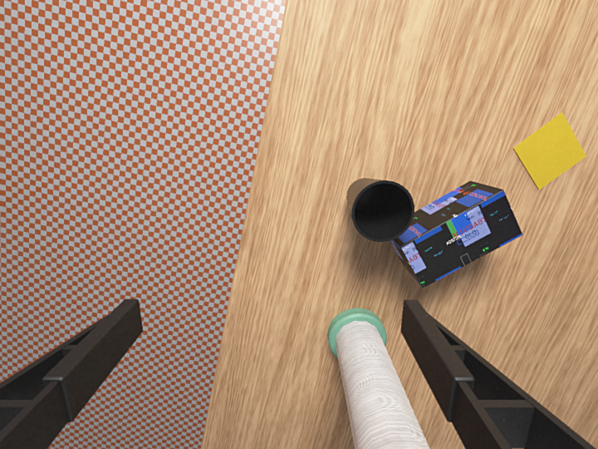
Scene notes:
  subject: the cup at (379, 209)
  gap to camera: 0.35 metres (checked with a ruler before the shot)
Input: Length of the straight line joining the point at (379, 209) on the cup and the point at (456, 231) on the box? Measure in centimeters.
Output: 7.8
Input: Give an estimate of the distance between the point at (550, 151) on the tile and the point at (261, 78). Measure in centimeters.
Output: 73.5
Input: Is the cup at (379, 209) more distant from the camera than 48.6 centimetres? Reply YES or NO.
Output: NO
